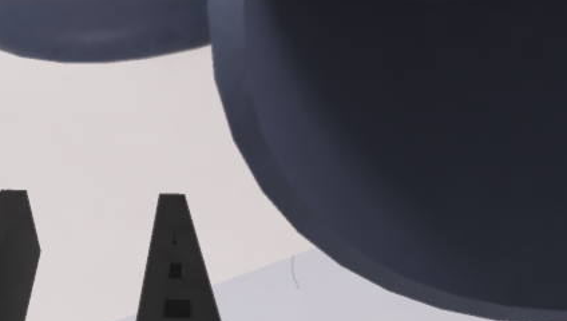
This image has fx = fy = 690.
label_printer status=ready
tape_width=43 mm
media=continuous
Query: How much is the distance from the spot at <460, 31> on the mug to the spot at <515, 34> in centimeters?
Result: approximately 1 cm
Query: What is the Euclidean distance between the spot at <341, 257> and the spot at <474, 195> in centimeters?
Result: approximately 3 cm
